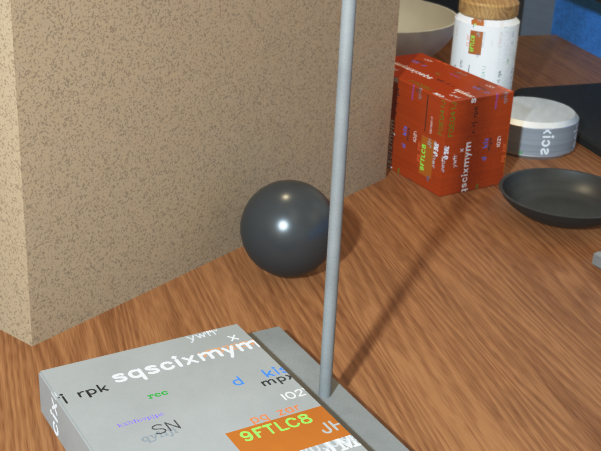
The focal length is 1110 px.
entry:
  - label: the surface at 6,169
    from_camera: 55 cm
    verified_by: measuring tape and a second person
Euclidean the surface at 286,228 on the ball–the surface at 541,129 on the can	31 cm
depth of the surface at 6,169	55 cm
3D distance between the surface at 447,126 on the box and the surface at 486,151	5 cm
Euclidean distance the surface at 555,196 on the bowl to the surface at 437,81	12 cm
